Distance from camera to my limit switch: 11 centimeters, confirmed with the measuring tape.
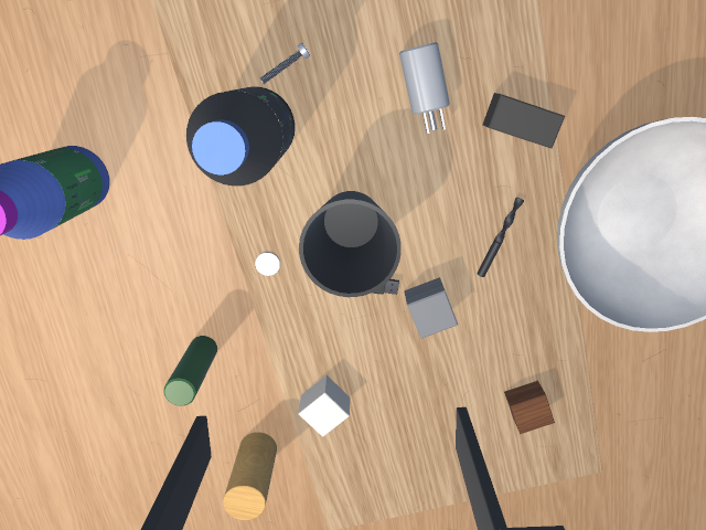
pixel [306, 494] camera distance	58.2 centimeters.
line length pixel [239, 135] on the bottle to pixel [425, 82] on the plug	16.2 centimeters.
